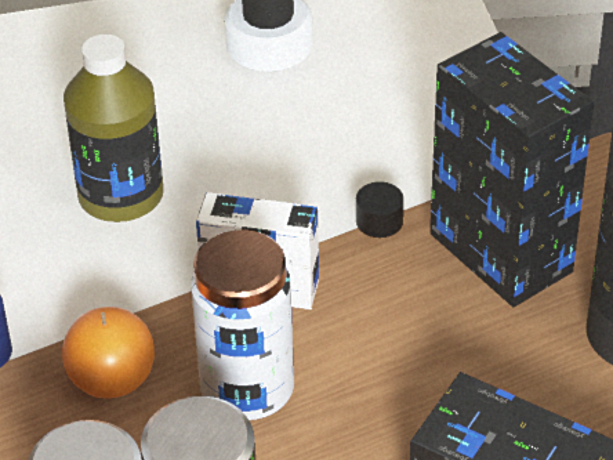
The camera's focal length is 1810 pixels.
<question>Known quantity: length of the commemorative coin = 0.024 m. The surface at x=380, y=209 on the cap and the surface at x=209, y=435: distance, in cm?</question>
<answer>About 31.9 cm apart.</answer>
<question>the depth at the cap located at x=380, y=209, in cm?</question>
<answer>Looks like 131.6 cm.</answer>
